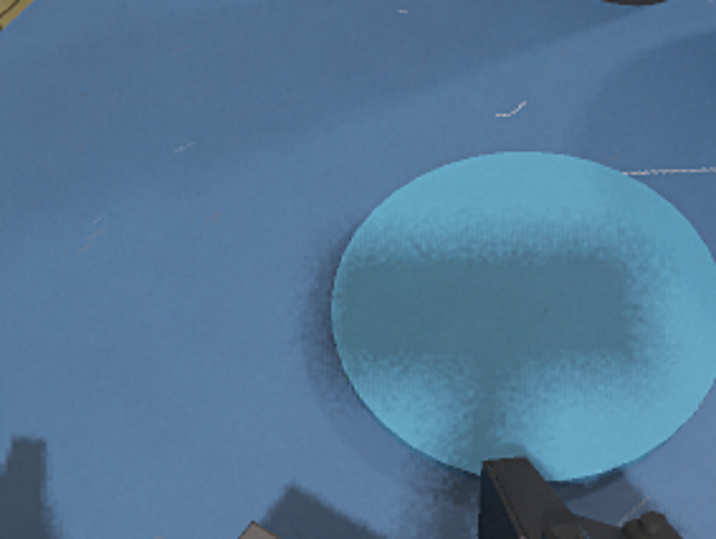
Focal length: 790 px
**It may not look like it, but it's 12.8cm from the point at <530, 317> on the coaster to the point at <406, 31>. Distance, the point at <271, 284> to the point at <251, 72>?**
9.3cm

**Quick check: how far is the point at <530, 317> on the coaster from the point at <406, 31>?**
12.8cm

